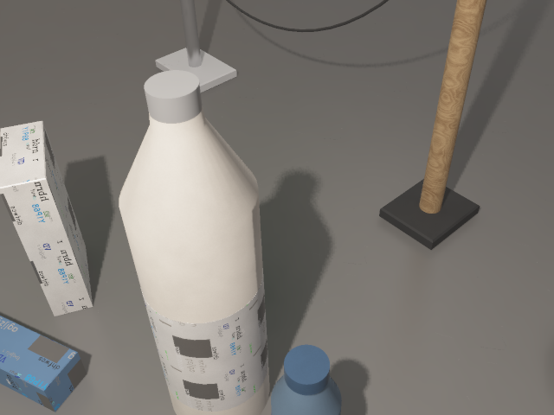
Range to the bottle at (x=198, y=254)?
It's roughly 35.5 cm from the lens.
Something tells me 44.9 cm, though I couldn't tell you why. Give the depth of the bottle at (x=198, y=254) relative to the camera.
About 35.5 cm.
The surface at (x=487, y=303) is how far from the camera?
Looks like 59.9 cm.
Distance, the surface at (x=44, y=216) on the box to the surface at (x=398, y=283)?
roughly 35.1 cm
